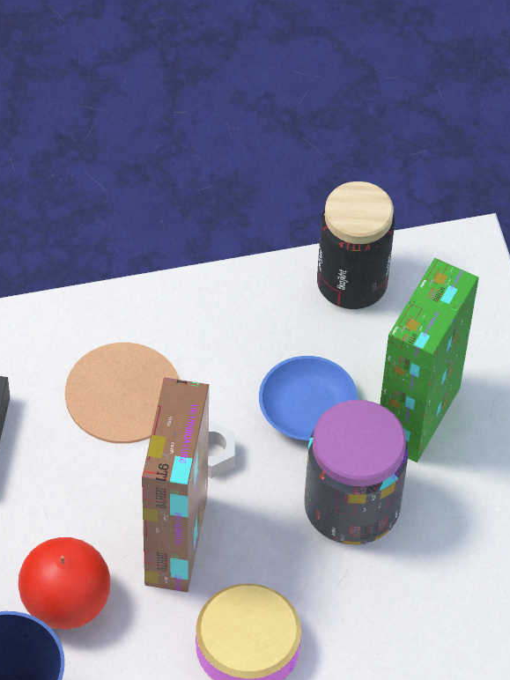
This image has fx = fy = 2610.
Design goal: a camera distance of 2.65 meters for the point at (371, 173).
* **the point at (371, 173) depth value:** 3.43 meters
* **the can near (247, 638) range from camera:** 2.1 meters
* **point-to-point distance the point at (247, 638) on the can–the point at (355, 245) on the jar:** 0.36 meters
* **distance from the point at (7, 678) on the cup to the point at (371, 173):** 1.46 meters
